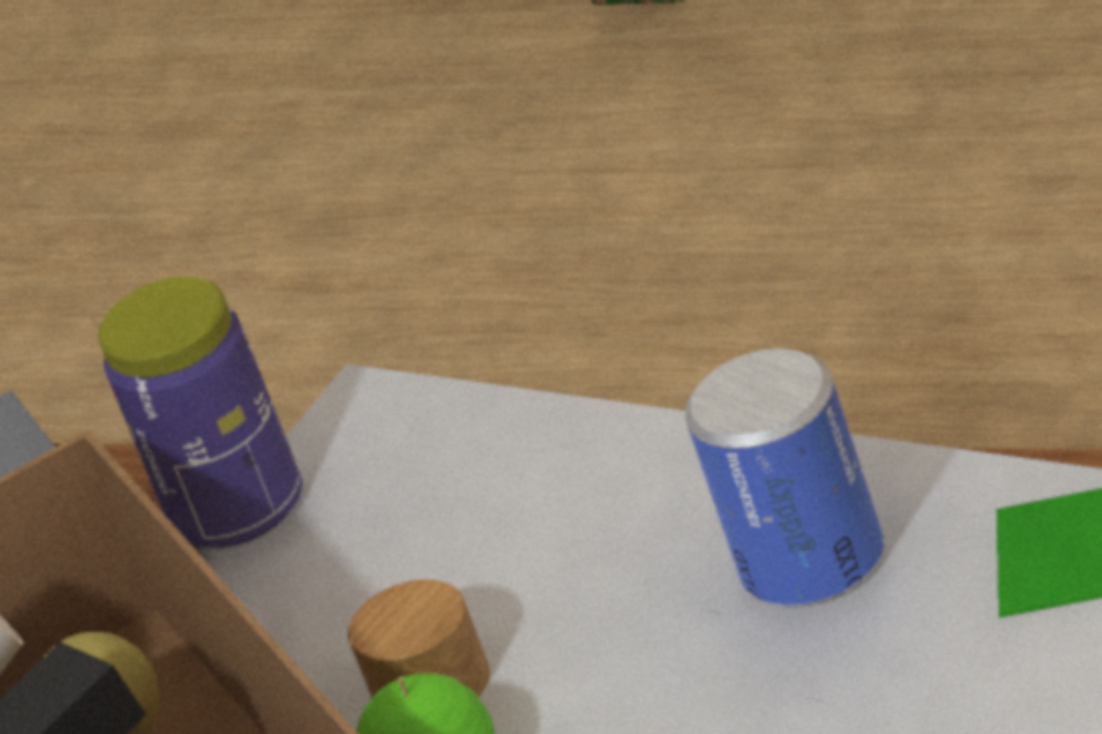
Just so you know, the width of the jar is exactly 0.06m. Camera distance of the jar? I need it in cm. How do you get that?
True size ≈ 6.0 cm (as stated)
Edges: (133, 438), (266, 385)
Size in pixels = √((266 - 133)² + (438 - 385)²) = 143 px
Focal length ≈ 6090 px
Distance from the camera = focal length · true size / size in pixels = 6090 · 6.0 / 143 = 255.5 cm
